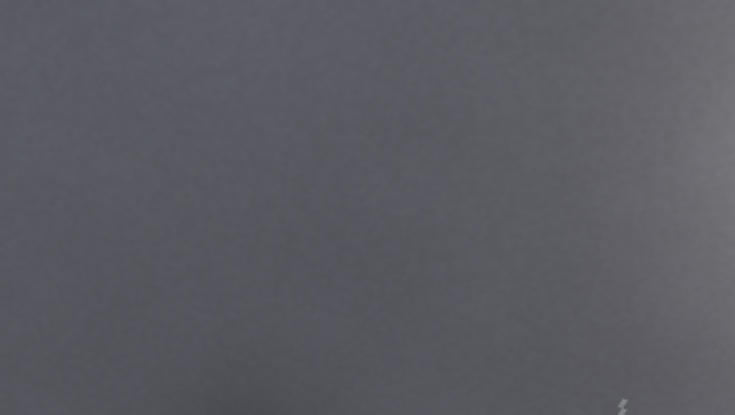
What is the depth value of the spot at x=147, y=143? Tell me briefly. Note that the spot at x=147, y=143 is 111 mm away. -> That's given as 111 mm.
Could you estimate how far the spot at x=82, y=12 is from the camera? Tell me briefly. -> That's 104 mm.
